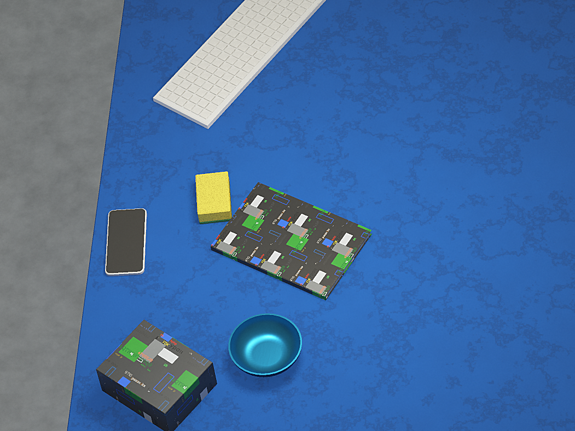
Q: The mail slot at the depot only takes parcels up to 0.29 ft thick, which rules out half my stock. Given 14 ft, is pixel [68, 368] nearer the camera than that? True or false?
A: false
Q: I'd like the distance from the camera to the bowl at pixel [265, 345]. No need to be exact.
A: 13 ft
